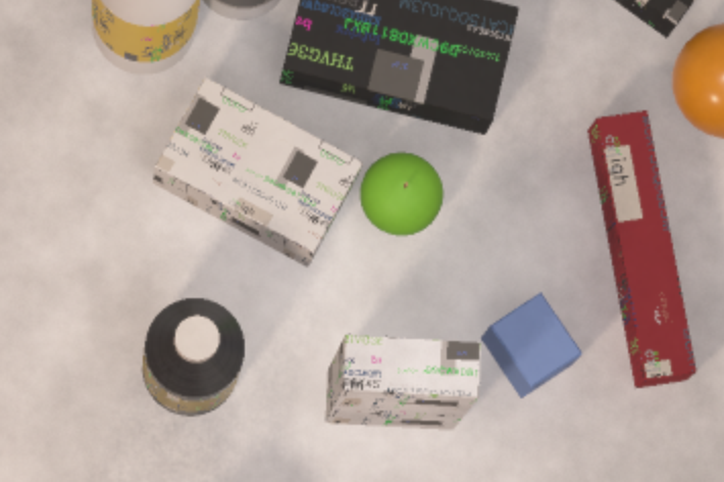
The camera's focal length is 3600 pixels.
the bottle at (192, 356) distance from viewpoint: 8 ft
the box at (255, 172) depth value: 8 ft
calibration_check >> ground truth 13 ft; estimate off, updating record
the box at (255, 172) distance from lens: 13 ft
